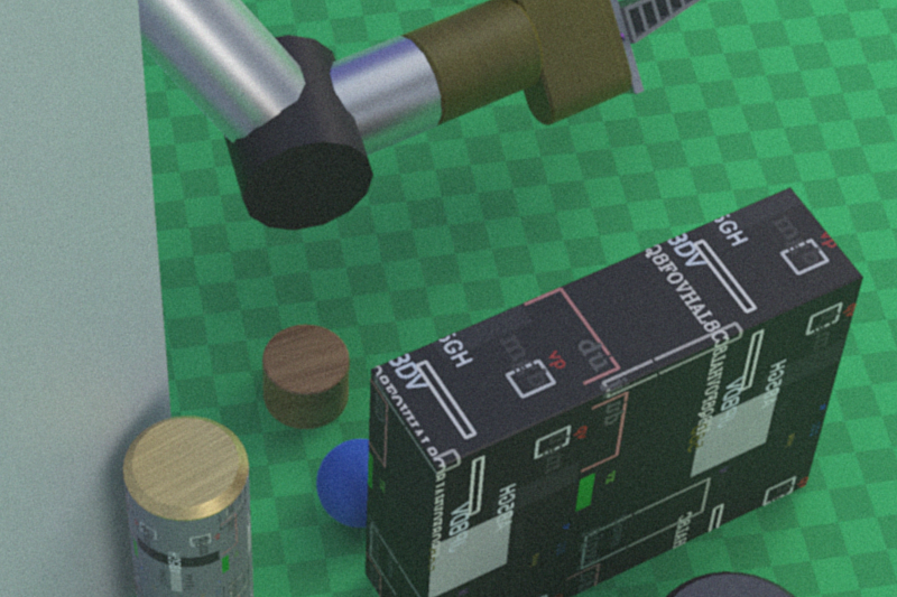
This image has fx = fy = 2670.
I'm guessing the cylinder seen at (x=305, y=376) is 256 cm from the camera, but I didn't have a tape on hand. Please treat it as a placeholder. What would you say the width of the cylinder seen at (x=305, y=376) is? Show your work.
Distance ~ 128.1 cm
Endpoints: (262, 376), (348, 376)
Apparent size = 348 - 262 = 86 px
True size = distance * apparent size / focal length = 128.1 * 86 / 2670 = 4.1 cm
